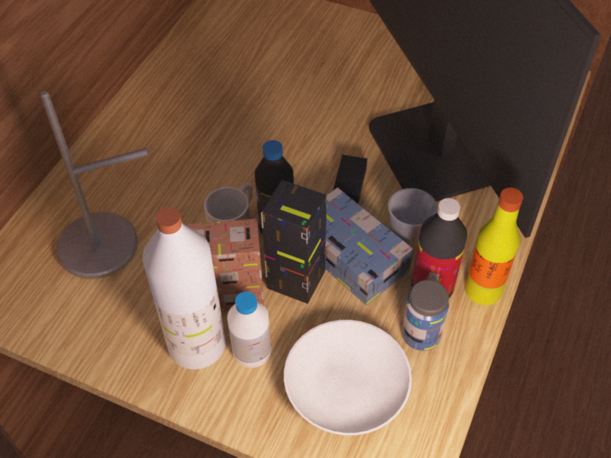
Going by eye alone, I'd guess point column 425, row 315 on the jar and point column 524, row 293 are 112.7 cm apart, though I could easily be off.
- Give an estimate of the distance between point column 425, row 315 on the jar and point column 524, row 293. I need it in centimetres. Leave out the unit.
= 112.2
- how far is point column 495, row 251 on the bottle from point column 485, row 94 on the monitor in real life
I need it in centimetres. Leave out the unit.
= 23.1
